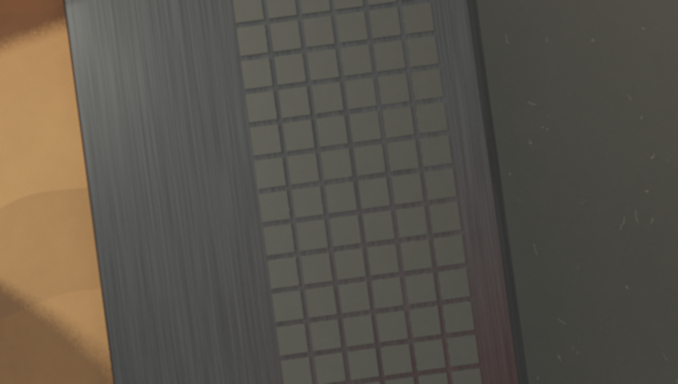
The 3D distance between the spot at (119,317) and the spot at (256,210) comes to 9.9cm.
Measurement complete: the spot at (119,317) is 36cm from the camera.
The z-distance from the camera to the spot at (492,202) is 36cm.
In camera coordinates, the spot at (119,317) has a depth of 36cm.
